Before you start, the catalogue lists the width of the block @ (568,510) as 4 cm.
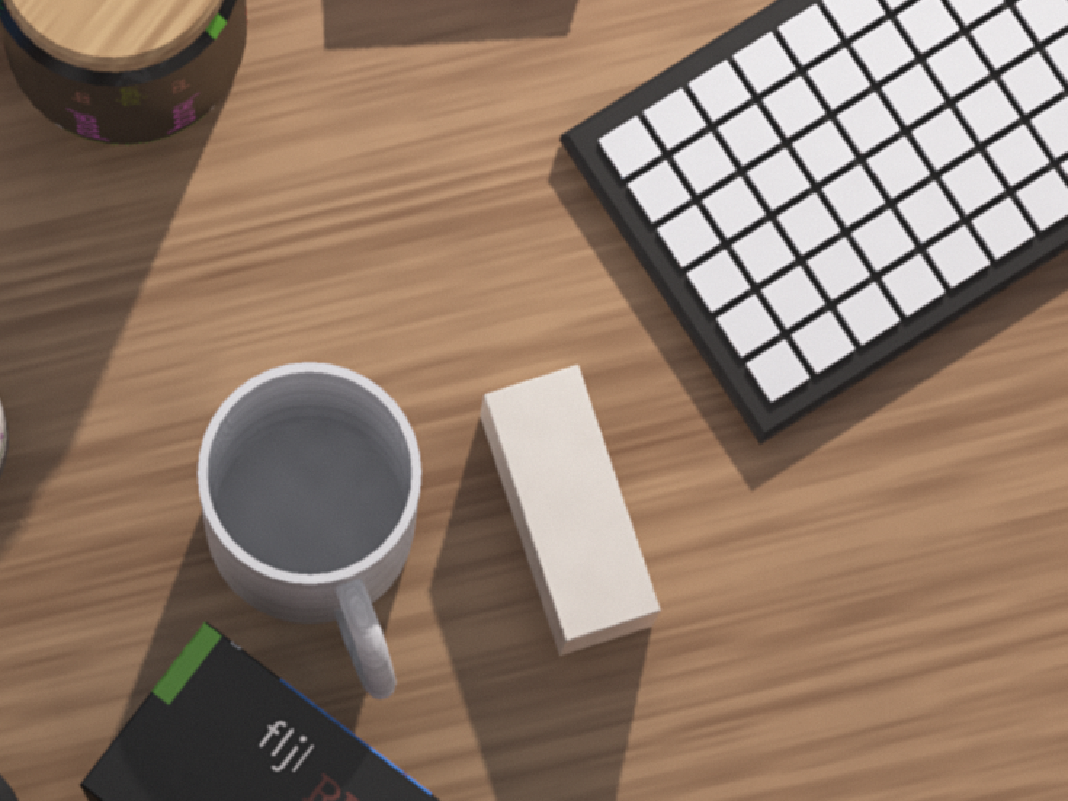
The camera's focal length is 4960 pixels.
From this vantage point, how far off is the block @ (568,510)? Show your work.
Real size ≈ 4.0 cm (as stated)
Endpoints: (518, 527), (620, 493)
Size in the image = √((620 - 518)² + (527 - 493)²) = 108 px
Distance = focal length × real size / size in the image = 4960 × 4.0 / 108 = 183.7 cm
